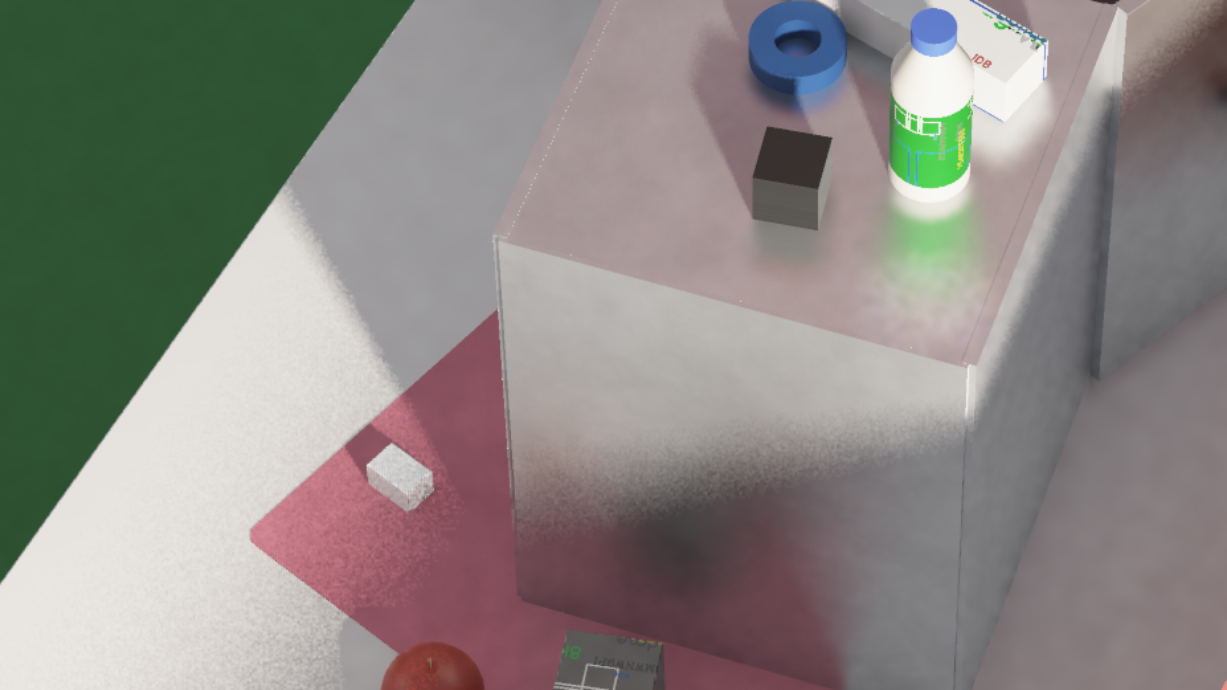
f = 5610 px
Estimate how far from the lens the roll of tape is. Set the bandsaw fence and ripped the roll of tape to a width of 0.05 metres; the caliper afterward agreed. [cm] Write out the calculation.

Actual size ≈ 5.0 cm (given)
Edges: (748, 47), (846, 47)
Size in the image = 846 − 748 = 98 px
Depth = focal length × actual size ÷ size in the image = 5610 × 5.0 ÷ 98 = 286.2 cm
